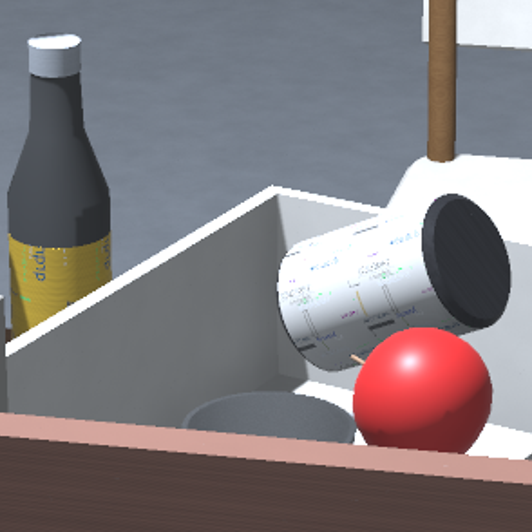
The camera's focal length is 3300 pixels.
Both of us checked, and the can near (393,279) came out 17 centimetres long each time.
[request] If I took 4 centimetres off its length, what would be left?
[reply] 13 centimetres
